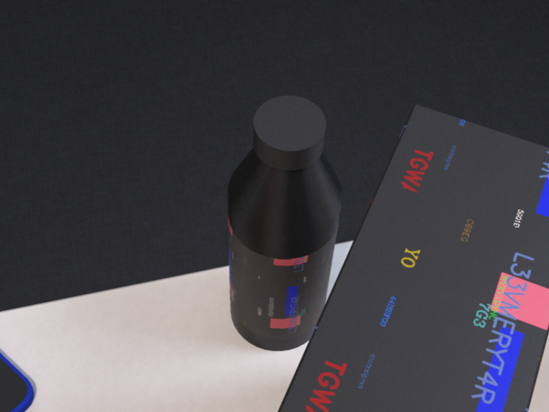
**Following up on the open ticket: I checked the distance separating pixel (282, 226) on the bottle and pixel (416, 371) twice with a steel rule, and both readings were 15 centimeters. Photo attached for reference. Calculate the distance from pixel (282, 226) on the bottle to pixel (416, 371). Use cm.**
15

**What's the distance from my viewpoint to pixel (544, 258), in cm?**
25.8

